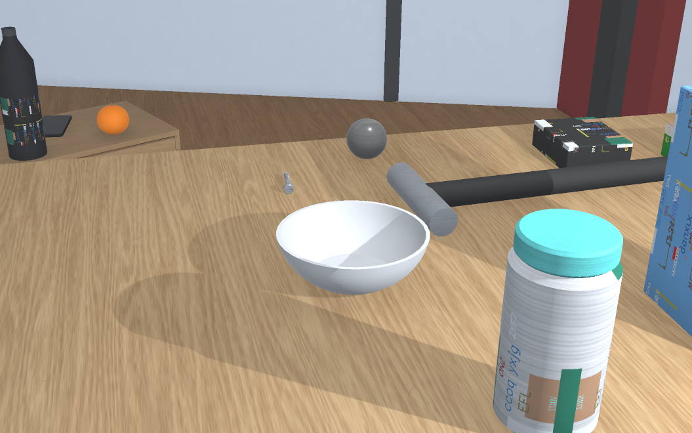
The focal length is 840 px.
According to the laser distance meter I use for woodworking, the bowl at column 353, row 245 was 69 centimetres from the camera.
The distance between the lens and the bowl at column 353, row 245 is 69 centimetres.
